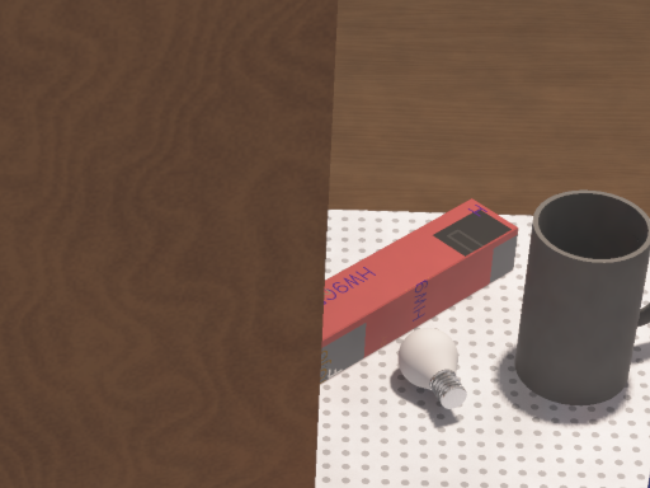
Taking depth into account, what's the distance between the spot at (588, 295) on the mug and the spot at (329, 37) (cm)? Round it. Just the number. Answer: 37
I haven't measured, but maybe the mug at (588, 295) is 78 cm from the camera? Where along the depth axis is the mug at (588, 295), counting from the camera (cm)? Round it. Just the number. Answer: 112
